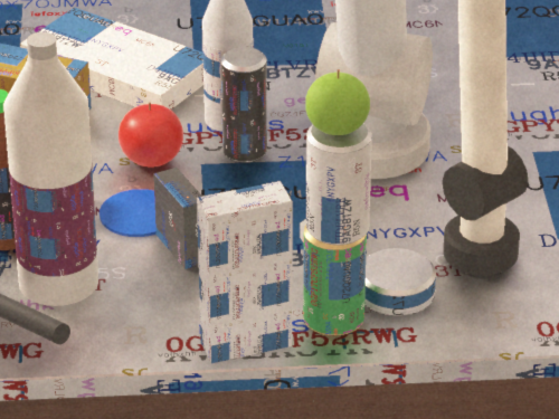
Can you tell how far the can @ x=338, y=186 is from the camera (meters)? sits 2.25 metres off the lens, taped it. The camera sees the can @ x=338, y=186 at a depth of 2.25 metres.
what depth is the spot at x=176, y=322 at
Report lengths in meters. The depth of the spot at x=176, y=322 is 2.39 metres.
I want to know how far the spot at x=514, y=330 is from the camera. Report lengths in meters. The depth of the spot at x=514, y=330 is 2.38 metres.
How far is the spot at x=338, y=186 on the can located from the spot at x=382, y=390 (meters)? As the crow flies, the spot at x=338, y=186 on the can to the spot at x=382, y=390 is 1.1 metres.
